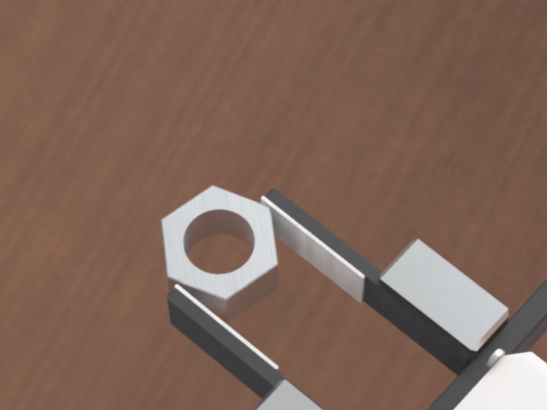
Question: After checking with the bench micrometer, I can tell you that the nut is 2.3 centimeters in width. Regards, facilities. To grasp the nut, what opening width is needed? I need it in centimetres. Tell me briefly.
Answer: The stated value is 2.3 cm.

